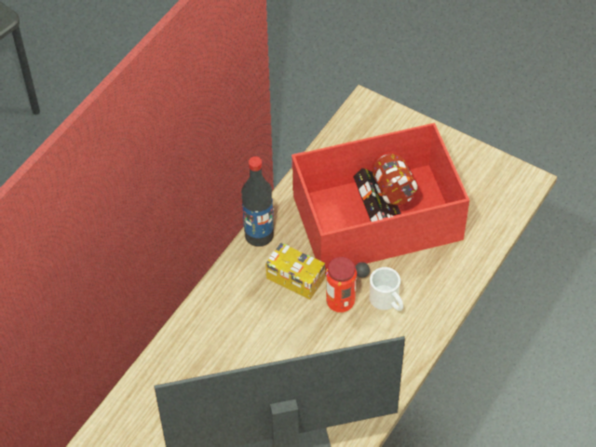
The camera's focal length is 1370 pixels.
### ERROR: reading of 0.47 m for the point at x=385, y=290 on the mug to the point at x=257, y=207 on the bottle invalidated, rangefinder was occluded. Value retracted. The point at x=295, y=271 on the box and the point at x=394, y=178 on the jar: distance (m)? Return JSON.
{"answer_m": 0.34}

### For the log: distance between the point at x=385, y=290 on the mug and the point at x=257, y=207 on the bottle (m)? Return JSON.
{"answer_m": 0.38}

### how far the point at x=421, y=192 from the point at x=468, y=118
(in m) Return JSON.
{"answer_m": 1.24}

